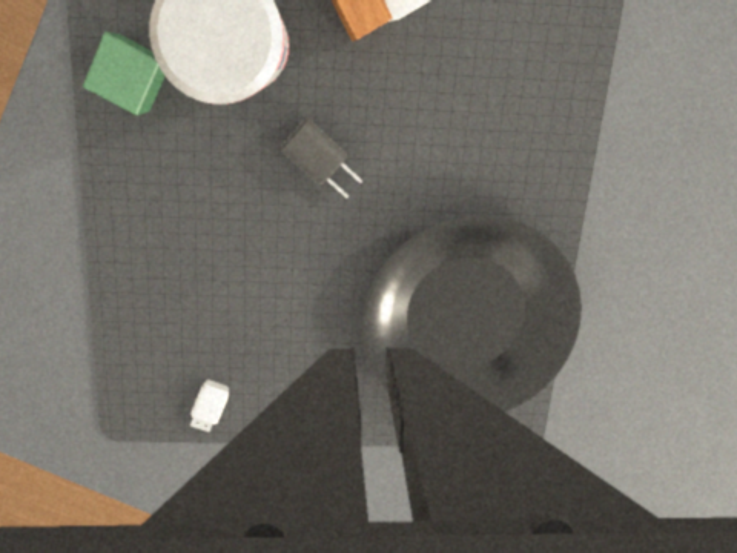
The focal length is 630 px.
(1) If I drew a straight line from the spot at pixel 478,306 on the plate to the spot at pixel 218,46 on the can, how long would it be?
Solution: Around 25.9 cm
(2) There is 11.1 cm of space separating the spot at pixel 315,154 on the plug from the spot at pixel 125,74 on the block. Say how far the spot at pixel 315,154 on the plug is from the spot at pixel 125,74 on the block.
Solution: 11.1 cm
